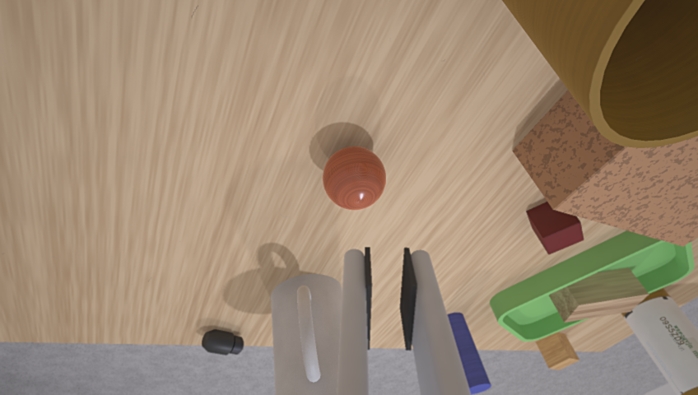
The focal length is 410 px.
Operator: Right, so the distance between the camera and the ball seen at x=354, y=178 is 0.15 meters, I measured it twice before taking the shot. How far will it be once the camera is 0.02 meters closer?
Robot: 0.13 meters.
